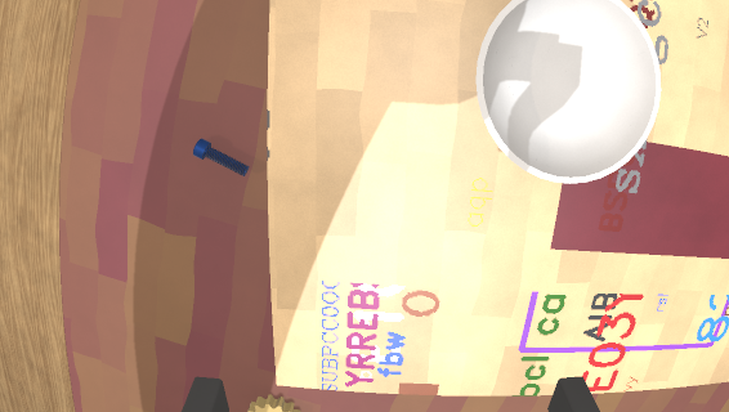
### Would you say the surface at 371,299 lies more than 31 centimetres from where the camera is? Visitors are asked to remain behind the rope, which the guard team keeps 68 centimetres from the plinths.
No

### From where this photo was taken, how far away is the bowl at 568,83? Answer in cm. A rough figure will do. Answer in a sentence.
The distance between the lens and the bowl at 568,83 is 20 centimetres.

